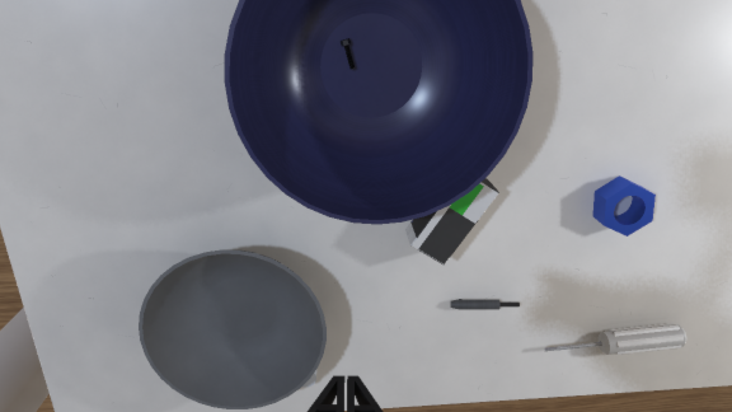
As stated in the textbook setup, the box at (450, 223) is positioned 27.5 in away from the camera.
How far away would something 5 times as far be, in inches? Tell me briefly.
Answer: That would be 137.5 in.
